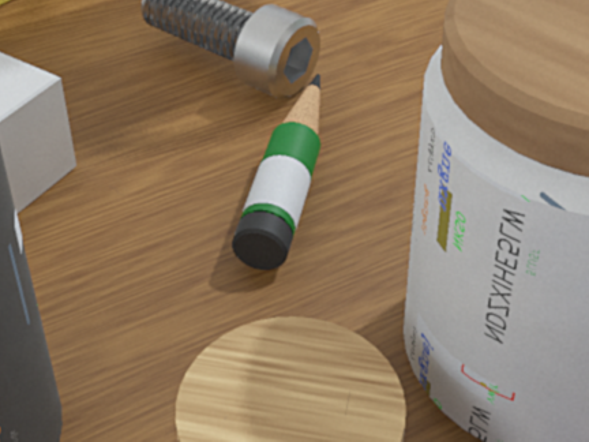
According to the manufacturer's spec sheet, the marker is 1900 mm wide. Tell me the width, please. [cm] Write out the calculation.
1900 mm can't be right, so I'll go by the picture.
Distance from the camera ≈ 32.5 cm
Edge pixels: (261, 163), (310, 179)
Size in pixels = √((310 − 261)² + (179 − 163)²) = 52 px
Focal length ≈ 1040 px
Actual size = distance from the camera × size in pixels / focal length = 32.5 × 52 / 1040 = 1.6 cm
